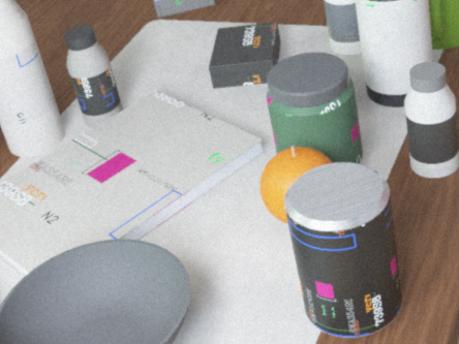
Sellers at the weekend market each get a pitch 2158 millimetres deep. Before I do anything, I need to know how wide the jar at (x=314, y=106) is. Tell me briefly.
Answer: The jar at (x=314, y=106): about 76 millimetres.
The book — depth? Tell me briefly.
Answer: The book sits about 880 millimetres away.
